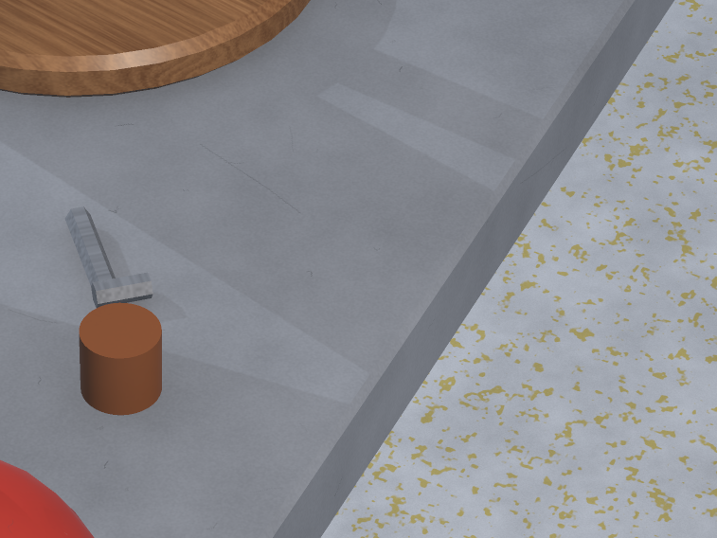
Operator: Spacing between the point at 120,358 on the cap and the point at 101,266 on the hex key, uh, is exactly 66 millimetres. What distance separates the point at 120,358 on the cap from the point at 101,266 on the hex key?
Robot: It comes to 66 millimetres.
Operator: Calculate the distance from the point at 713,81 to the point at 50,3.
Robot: 1594 millimetres
